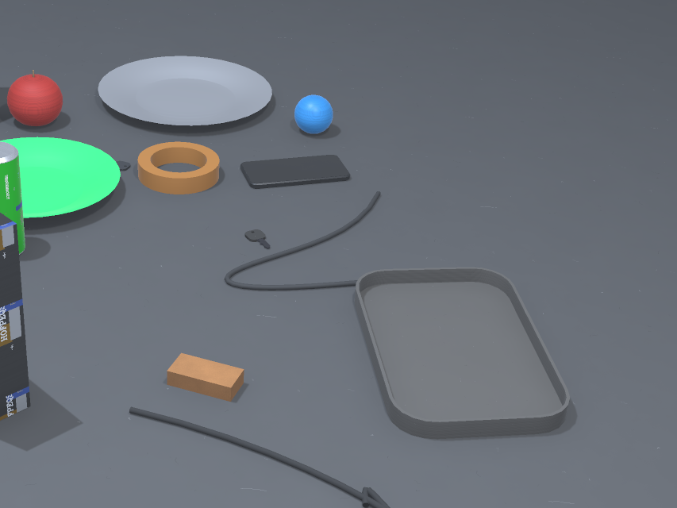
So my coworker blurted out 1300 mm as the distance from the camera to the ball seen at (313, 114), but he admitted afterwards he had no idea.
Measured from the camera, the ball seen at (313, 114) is 1778 mm away.
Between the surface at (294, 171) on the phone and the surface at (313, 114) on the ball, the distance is 128 mm.
